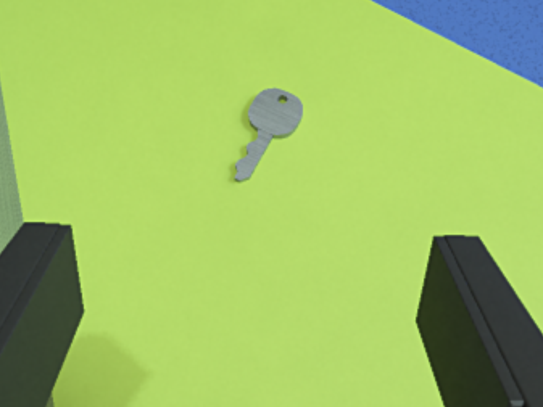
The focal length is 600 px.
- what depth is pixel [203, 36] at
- 25.9 cm
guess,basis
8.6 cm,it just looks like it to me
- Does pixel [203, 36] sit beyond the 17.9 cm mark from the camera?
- Yes
